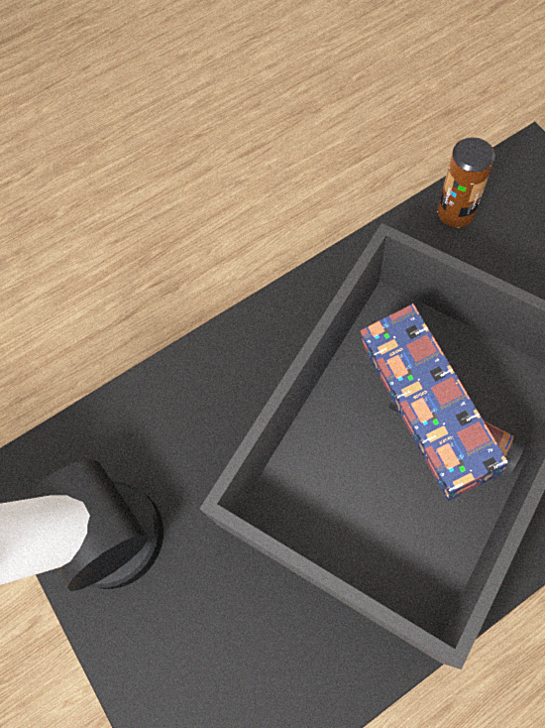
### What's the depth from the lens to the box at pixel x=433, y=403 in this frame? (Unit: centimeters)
71.6 centimetres.

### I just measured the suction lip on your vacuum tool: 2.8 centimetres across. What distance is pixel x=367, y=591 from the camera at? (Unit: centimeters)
76.6 centimetres.

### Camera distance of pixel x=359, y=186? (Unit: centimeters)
178.6 centimetres.

